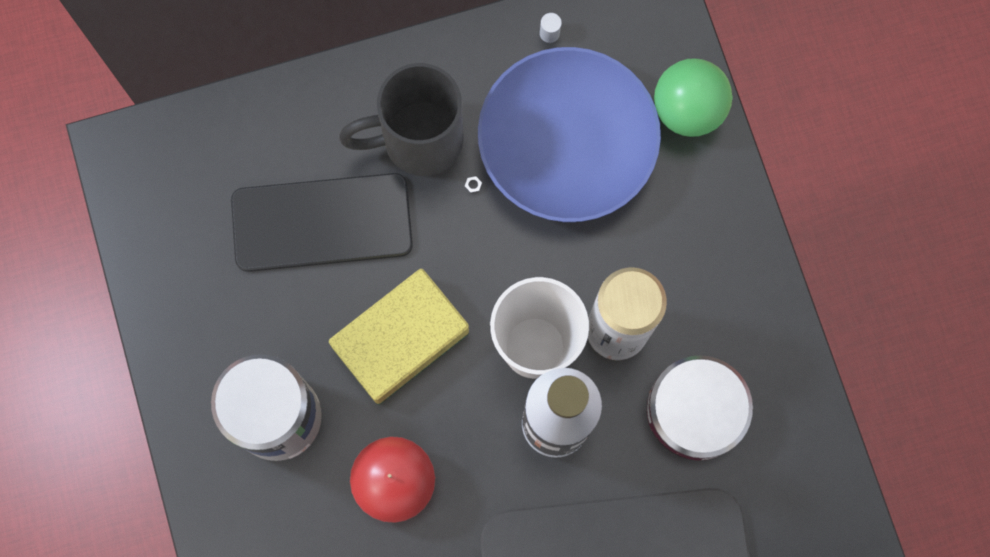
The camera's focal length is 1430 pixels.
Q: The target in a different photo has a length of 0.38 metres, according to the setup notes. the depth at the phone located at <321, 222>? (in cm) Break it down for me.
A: Actual size: about 15.3 cm
Endpoints: (232, 230), (409, 213)
Size in the image = sqrt((409 - 232)^2 + (230 - 213)^2) = 178 px
Distance = focal length * actual size / size in the image = 1430 * 15.3 / 178 = 122.9 cm
